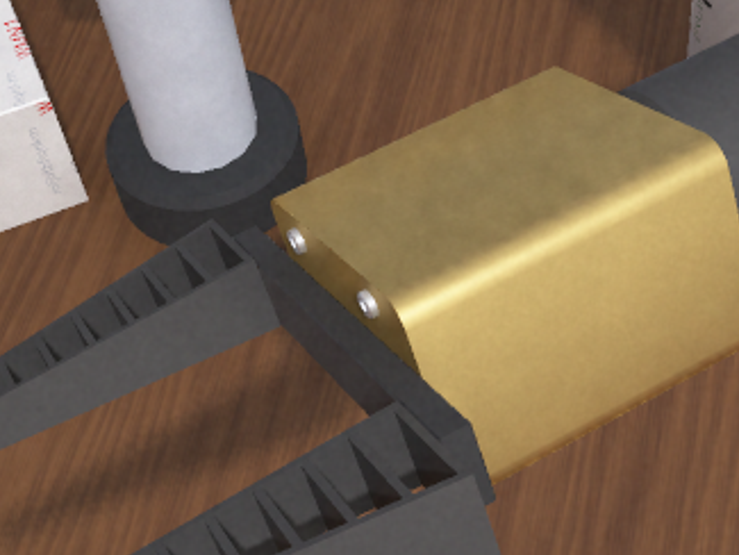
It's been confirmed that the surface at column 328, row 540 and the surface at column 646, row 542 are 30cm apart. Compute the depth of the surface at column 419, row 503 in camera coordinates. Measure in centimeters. 17.4cm
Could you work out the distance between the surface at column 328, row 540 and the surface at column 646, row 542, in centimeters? 30cm
